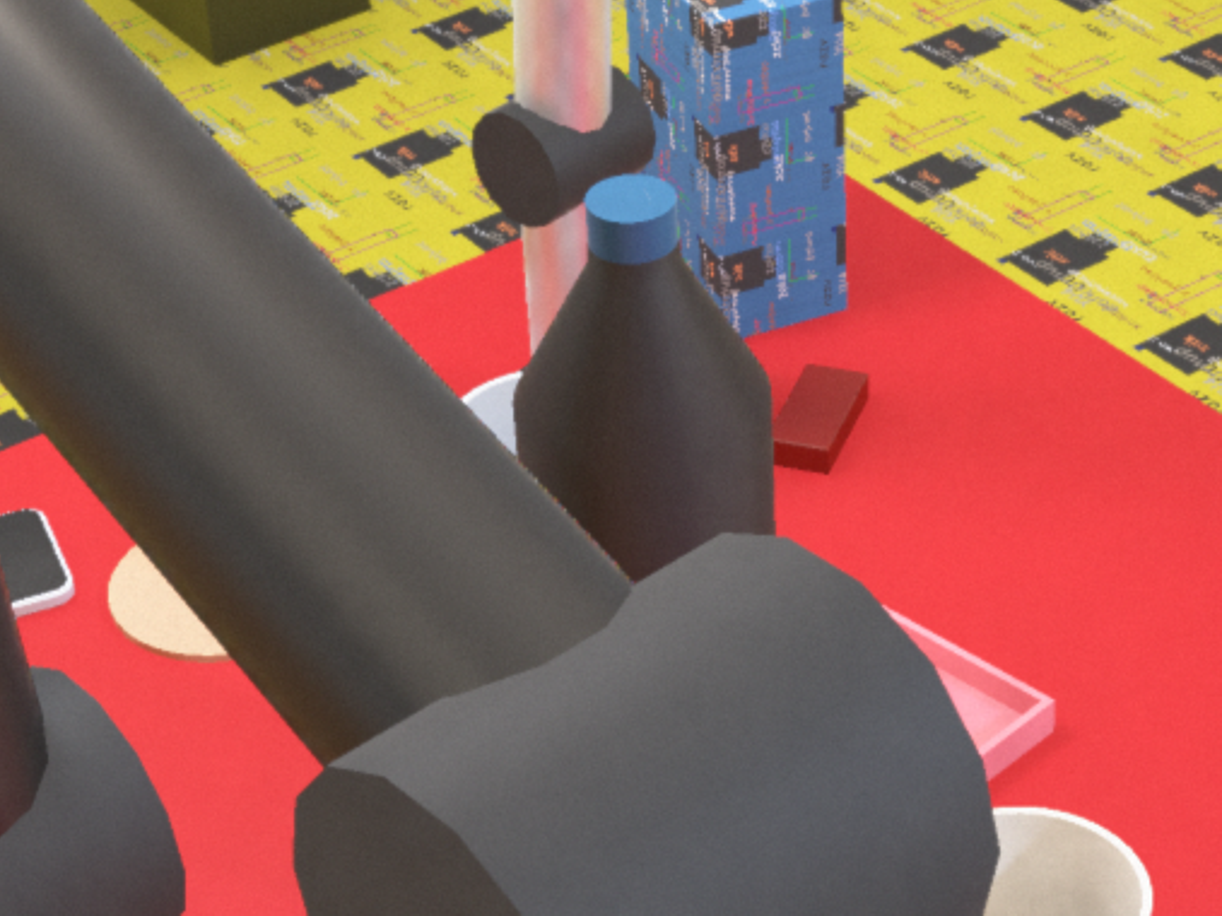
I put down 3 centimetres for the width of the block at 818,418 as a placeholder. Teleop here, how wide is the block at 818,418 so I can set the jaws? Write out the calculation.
Distance from the camera ≈ 146.9 cm
Edges: (787, 402), (848, 433)
Apparent size = √((848 - 787)² + (433 - 402)²) = 68 px
Focal length ≈ 3280 px
Real size = distance from the camera × apparent size / focal length = 146.9 × 68 / 3280 = 3.0 cm
